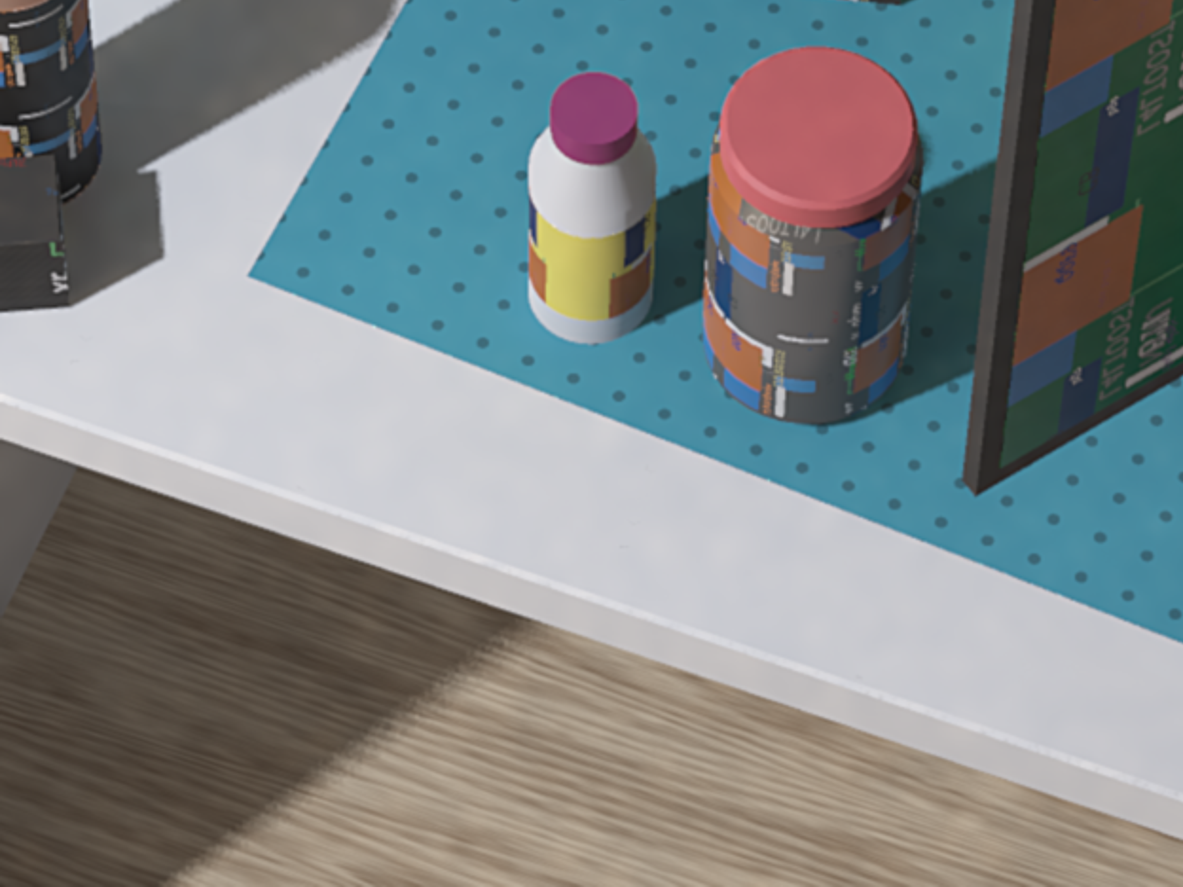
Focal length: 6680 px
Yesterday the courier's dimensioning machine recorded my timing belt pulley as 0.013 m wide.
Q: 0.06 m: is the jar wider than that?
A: yes
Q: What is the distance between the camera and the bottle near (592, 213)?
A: approx. 2.29 m
